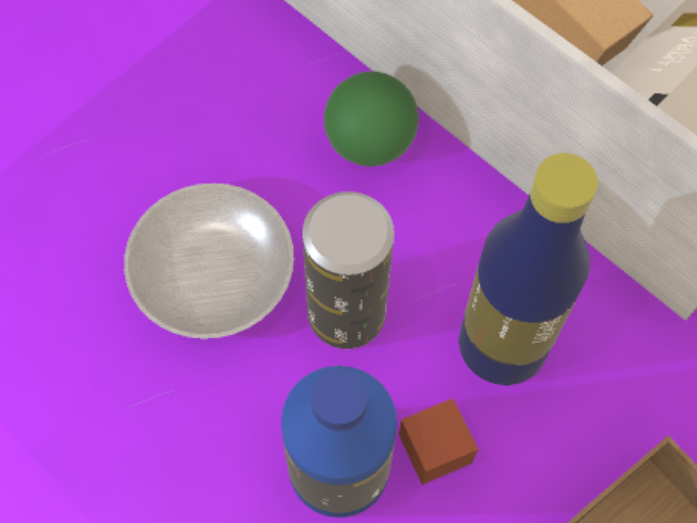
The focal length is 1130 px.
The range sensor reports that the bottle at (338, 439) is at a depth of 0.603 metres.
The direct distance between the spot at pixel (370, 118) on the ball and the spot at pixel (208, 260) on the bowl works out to 0.149 metres.
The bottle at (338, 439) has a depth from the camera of 0.603 metres.
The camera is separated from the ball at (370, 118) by 0.762 metres.
